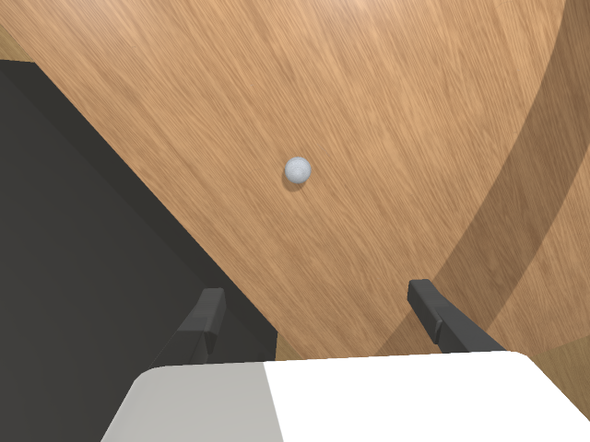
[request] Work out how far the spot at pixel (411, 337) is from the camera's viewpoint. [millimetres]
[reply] 604 millimetres.
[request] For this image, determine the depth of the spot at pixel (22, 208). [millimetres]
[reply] 580 millimetres.
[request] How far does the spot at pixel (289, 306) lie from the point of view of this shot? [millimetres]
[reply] 575 millimetres.
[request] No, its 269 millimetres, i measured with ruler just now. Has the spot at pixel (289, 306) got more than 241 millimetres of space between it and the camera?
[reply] Yes.
